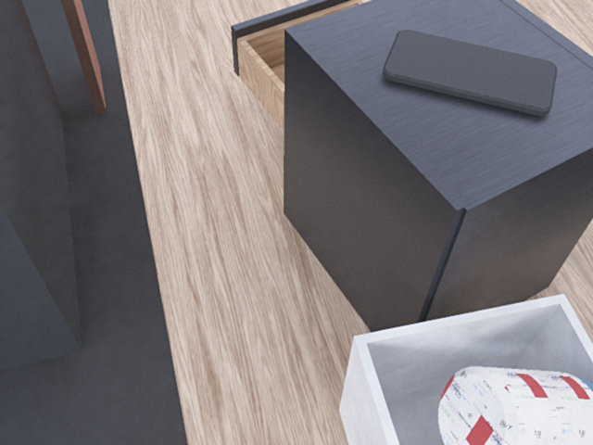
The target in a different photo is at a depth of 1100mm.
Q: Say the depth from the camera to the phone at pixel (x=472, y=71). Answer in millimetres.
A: Maybe 566mm.
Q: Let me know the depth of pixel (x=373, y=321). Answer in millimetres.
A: Somewhere near 713mm.
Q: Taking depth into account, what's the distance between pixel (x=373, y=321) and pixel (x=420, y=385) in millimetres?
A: roughly 94mm
